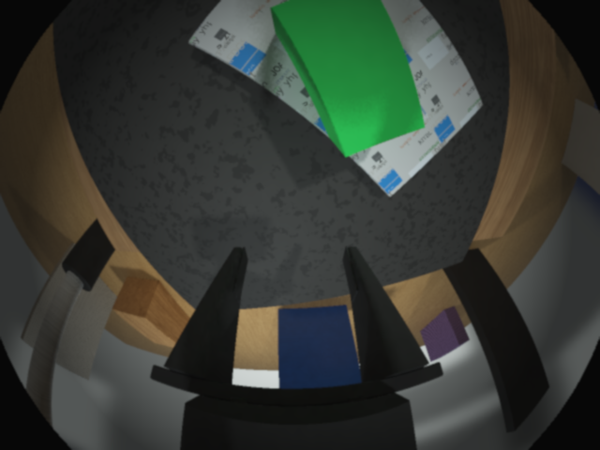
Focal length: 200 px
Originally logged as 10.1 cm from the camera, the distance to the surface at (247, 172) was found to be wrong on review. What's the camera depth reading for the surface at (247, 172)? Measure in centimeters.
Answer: Approx. 14.5 cm.
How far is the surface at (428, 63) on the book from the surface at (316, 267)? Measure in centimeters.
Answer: Approx. 22.1 cm.
